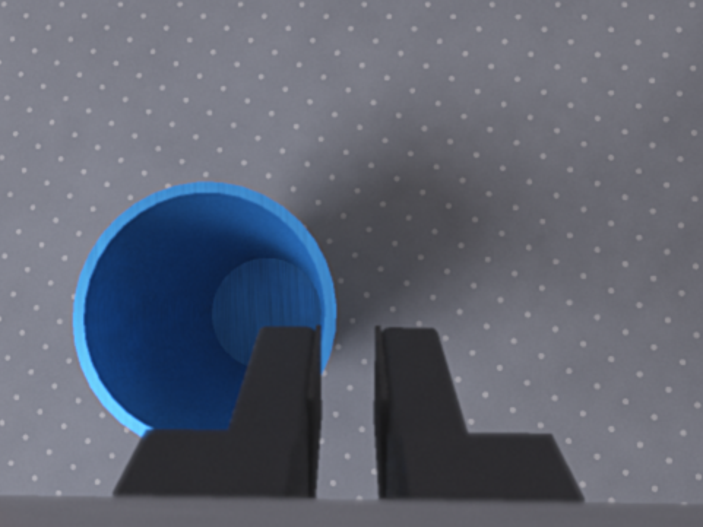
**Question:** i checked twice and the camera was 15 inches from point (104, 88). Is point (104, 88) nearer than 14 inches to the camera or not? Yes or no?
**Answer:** no

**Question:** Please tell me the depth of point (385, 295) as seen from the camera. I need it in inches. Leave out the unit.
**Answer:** 14.3

